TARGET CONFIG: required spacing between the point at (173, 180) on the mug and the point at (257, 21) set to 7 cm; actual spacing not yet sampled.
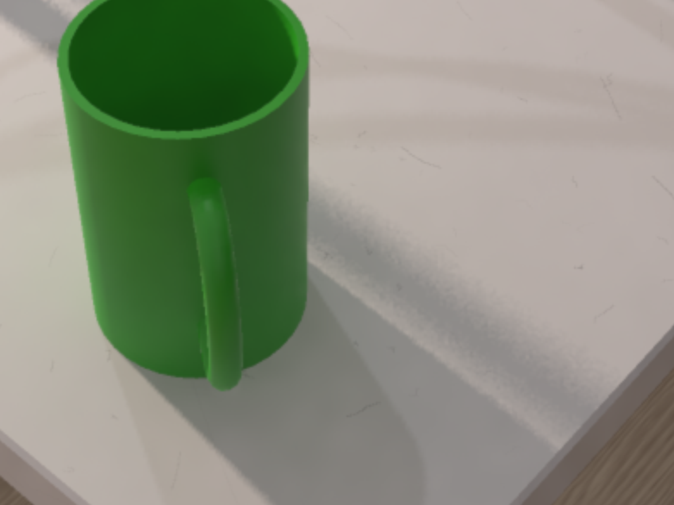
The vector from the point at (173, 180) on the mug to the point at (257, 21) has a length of 6.6 cm.
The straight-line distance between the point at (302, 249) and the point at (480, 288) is 7.1 cm.
